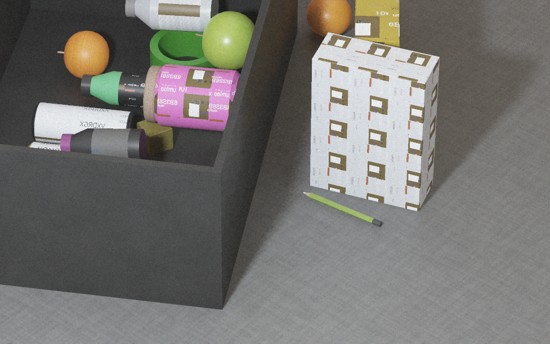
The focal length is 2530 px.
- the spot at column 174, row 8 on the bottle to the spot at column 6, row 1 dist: 0.24 m
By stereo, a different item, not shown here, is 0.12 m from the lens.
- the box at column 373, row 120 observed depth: 3.25 m
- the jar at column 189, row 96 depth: 3.34 m
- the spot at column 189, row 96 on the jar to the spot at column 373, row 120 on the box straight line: 0.26 m
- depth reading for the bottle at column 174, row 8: 3.5 m
